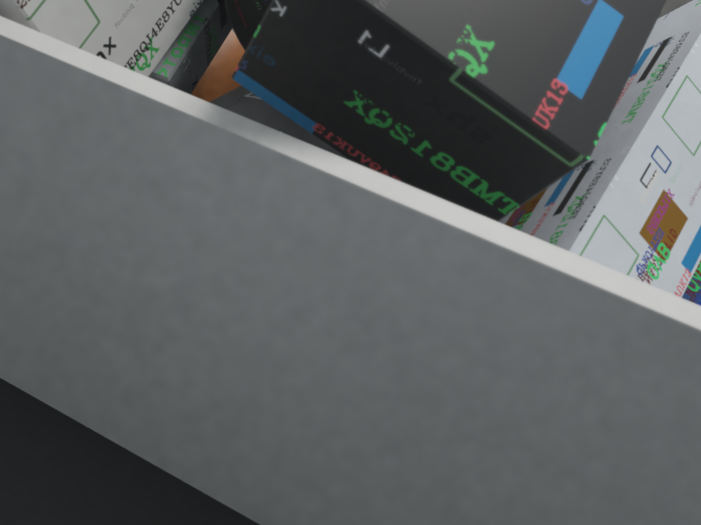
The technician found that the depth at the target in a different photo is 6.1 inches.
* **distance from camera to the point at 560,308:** 8.8 inches
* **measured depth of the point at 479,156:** 10.3 inches
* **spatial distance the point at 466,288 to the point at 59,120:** 4.7 inches
